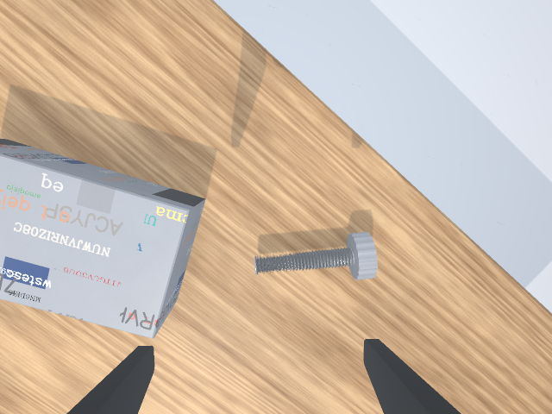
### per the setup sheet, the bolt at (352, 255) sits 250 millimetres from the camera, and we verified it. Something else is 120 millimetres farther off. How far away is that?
370 millimetres.

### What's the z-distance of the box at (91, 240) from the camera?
Roughly 204 millimetres.

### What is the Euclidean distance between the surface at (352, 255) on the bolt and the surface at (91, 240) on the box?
Roughly 183 millimetres.

